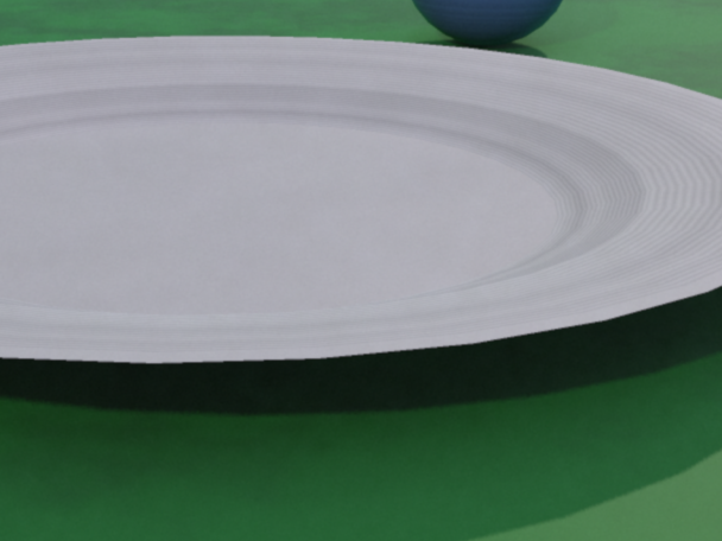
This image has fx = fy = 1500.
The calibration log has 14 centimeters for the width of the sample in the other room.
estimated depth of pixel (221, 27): 47.2 centimeters.
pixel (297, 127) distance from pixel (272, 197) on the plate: 5.6 centimeters.
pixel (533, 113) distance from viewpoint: 31.5 centimeters.
